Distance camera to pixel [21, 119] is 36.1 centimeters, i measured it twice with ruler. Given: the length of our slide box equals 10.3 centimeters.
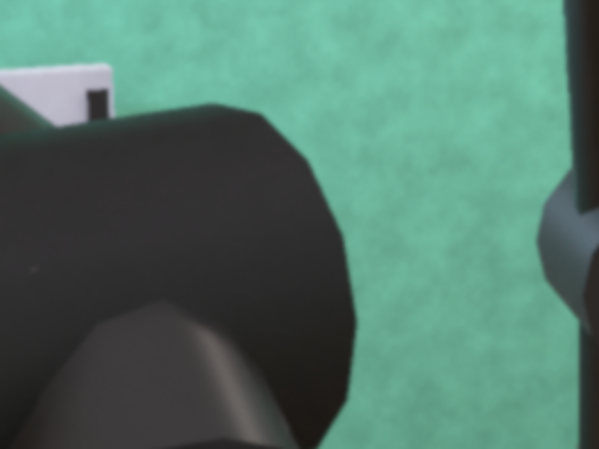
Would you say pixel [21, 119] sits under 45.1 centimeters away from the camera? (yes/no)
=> Yes.
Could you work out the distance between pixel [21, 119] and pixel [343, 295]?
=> 6.9 centimeters.
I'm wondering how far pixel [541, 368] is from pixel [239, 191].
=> 214.3 centimeters.
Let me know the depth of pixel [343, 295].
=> 34.6 centimeters.
